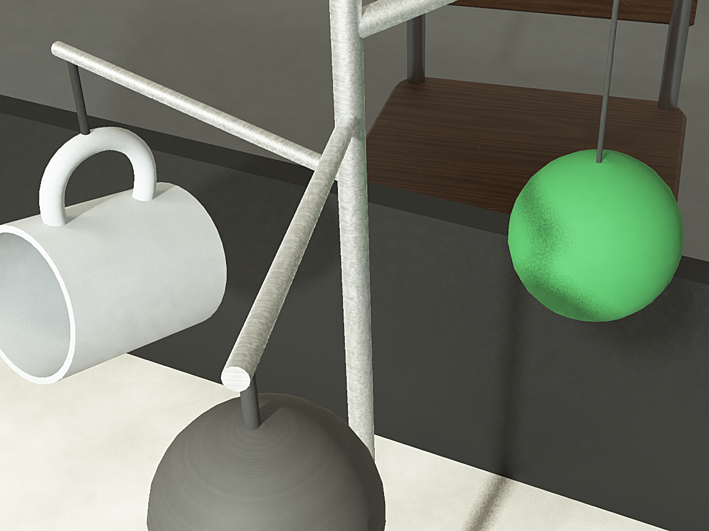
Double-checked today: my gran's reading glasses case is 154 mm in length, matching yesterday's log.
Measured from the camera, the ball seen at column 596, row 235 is 405 mm away.
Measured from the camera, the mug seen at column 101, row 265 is 468 mm away.
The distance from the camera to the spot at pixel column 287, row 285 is 264 mm.
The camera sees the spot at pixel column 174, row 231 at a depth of 500 mm.
